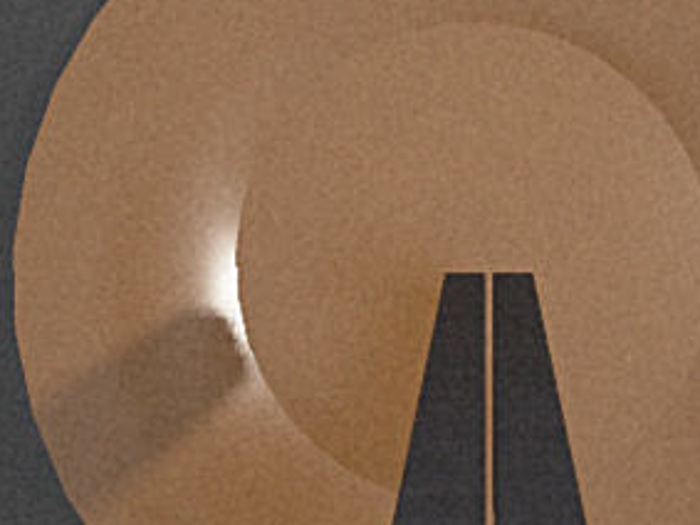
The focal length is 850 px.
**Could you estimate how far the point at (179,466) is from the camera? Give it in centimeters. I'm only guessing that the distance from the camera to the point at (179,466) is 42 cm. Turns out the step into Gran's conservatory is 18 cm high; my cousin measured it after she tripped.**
That's 17 cm.

